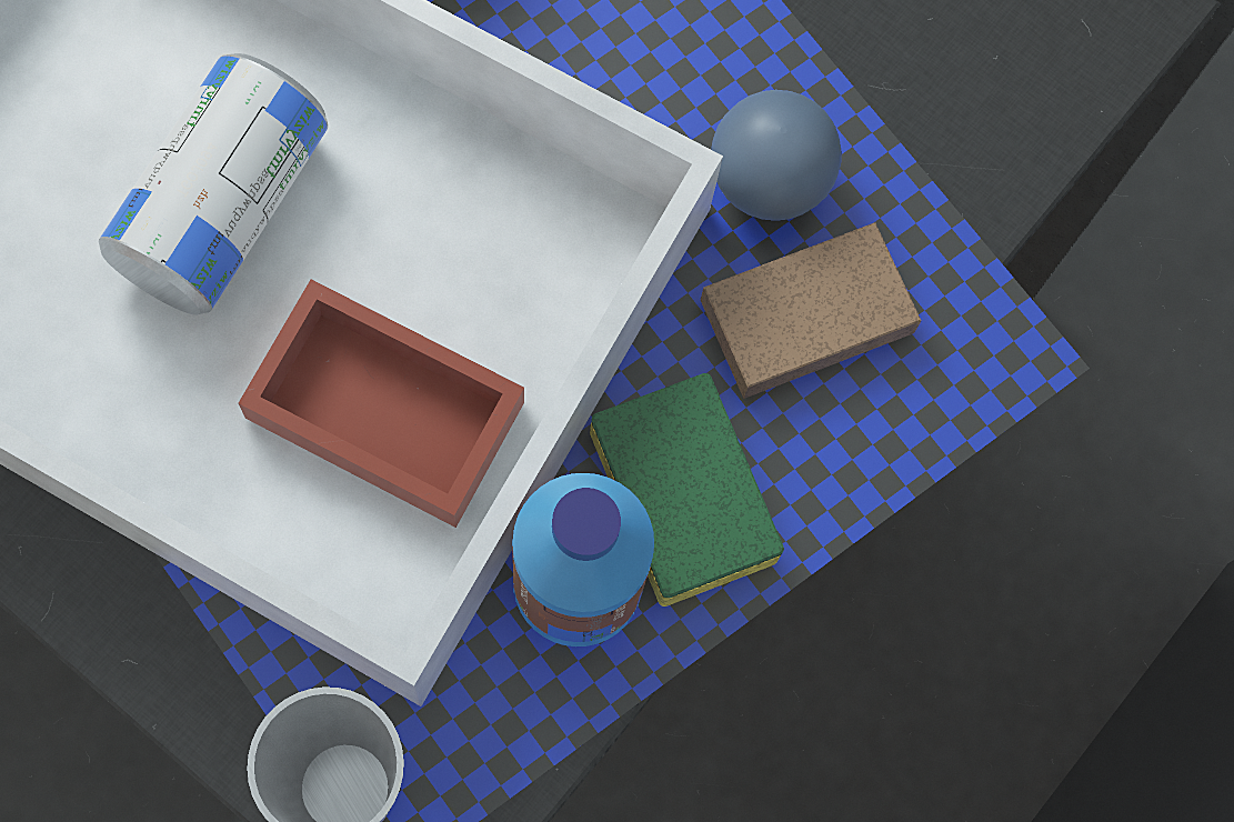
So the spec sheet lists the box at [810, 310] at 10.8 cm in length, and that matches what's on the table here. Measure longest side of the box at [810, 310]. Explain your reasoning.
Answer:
True span = 10.8 cm, as given
Answer: 10.8 cm
